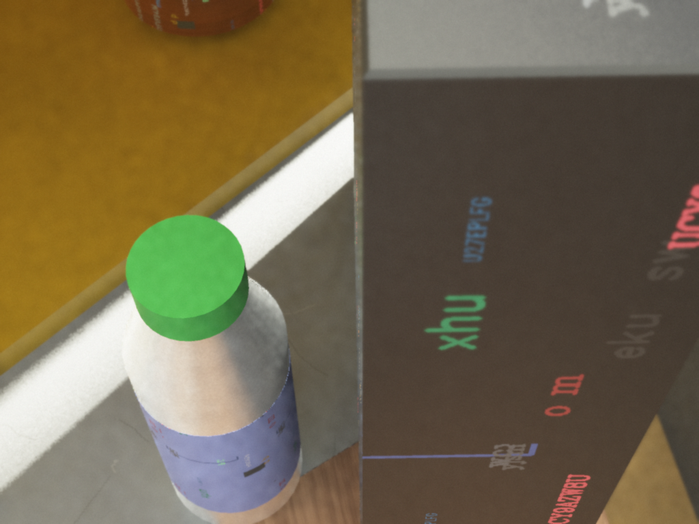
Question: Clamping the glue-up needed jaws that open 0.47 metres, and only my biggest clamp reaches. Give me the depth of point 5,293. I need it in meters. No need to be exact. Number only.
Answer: 0.44

